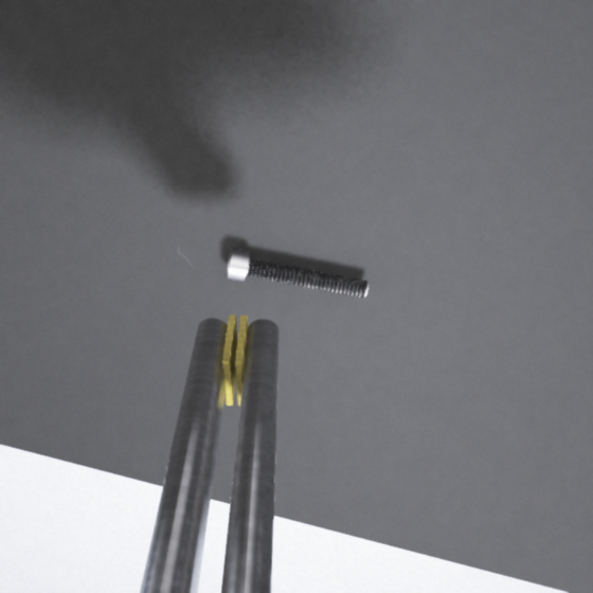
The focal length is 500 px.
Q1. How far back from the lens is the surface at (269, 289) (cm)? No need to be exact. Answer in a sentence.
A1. It's 16 cm away.

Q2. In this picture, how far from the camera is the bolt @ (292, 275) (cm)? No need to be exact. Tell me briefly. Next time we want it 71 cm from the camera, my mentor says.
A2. Somewhere near 15 cm.

